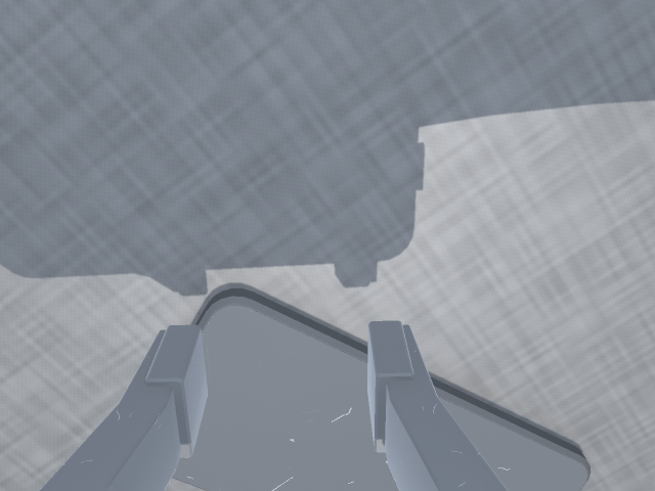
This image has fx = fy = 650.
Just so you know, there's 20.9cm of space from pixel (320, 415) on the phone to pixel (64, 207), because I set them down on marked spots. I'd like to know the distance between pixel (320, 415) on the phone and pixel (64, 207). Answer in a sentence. No need to estimate: it's 20.9cm.
